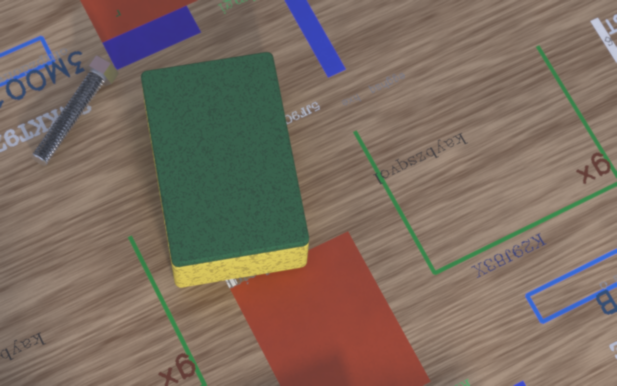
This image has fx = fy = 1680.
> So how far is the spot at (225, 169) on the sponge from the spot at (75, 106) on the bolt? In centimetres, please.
~9.6cm
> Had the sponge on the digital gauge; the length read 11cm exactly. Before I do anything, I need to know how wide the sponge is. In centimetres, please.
6.8cm wide.
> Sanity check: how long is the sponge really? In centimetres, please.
No need to estimate: it's 11cm.
